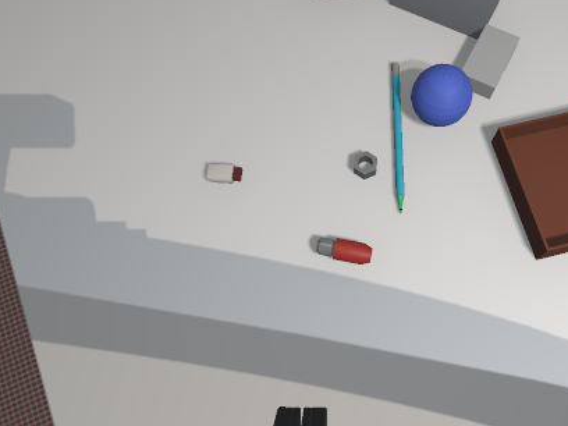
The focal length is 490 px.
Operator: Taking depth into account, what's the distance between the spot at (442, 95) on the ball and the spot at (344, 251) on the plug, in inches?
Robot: 5.7 inches
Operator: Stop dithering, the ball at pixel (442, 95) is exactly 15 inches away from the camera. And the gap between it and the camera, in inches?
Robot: 15 inches
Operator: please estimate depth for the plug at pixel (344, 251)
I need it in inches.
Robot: 14.7 inches
